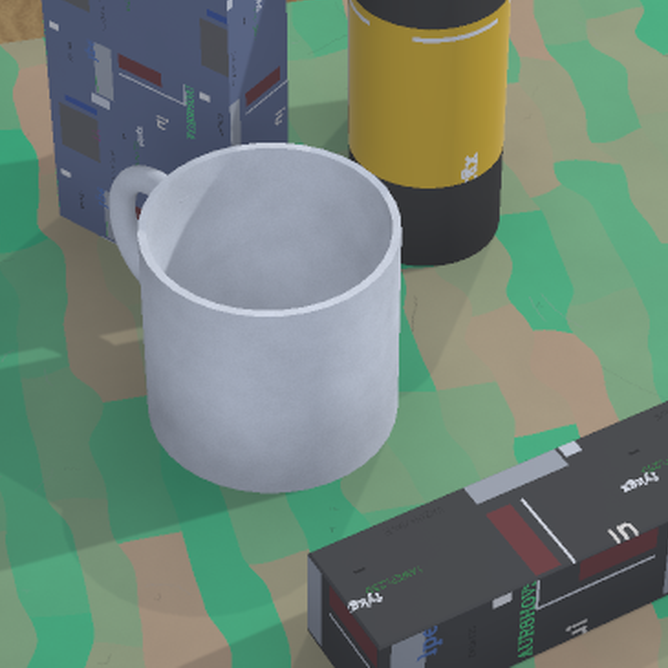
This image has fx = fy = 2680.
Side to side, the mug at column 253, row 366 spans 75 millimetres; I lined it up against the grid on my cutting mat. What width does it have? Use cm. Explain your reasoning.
Actual size = 7.5 cm (as stated)
There's nothing to calculate: the width is 7.5 cm.
